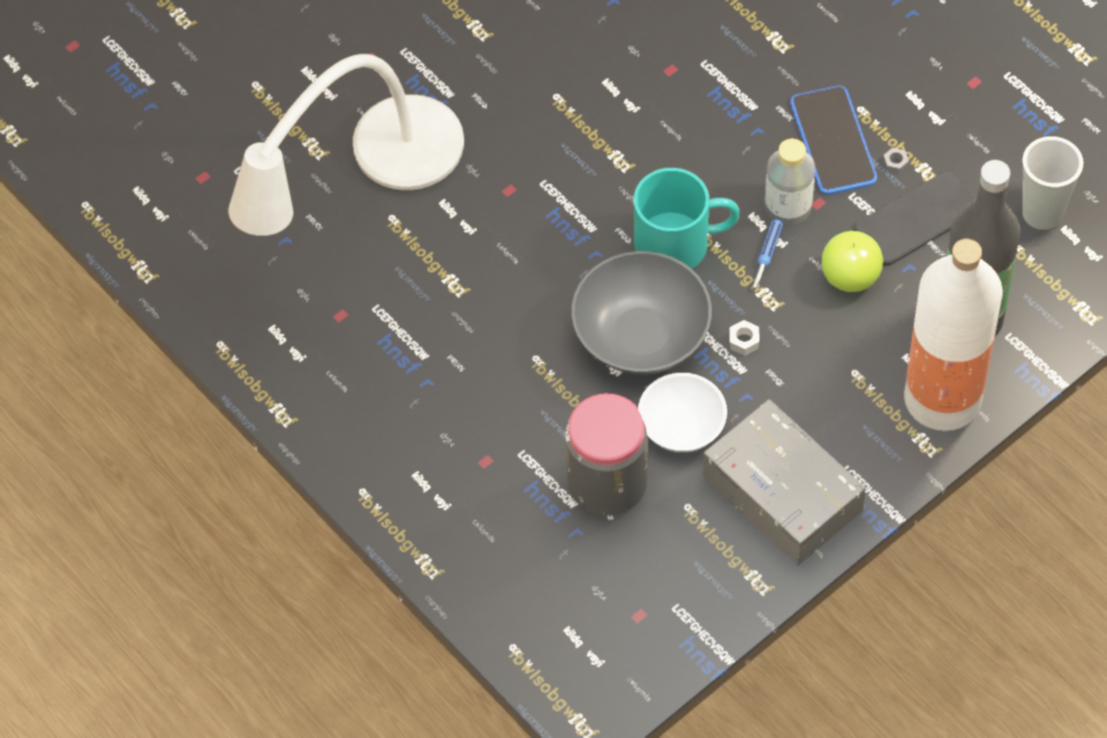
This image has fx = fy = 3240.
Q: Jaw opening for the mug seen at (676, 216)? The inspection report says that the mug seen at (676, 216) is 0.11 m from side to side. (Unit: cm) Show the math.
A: True span ≈ 11.0 cm (from the question)
There's nothing to calculate: the width is 11.0 cm.
